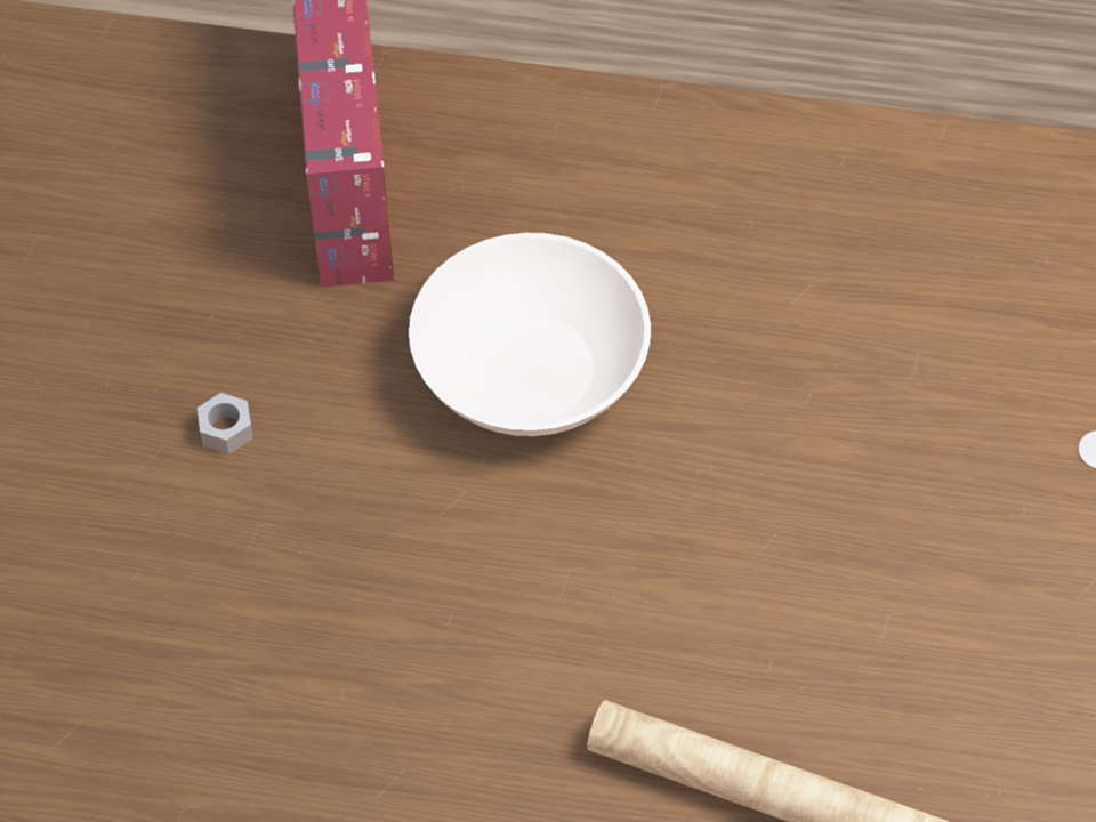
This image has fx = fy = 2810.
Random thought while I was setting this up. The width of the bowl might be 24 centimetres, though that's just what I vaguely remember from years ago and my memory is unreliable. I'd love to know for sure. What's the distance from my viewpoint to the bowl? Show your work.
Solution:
Physical size ≈ 11.9 cm
Opposite edges: (427, 282), (630, 383)
Apparent size = √((630 − 427)² + (383 − 282)²) = 227 px
Depth = focal length × physical size / apparent size = 2810 × 11.9 / 227 = 147.3 cm
